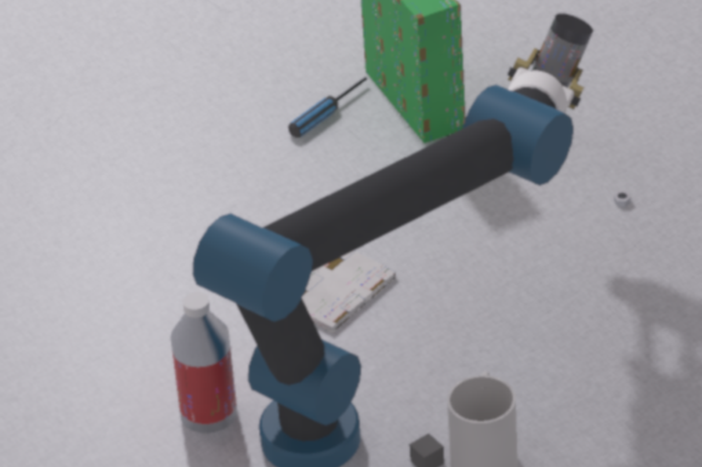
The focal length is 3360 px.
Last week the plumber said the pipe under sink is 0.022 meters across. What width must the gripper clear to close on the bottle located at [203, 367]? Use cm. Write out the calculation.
Distance ≈ 387.4 cm
Endpoints: (173, 366), (231, 358)
Size in pixels = √((231 - 173)² + (366 - 358)²) = 59 px
Real size = distance · size in pixels / focal length = 387.4 · 59 / 3360 = 6.8 cm
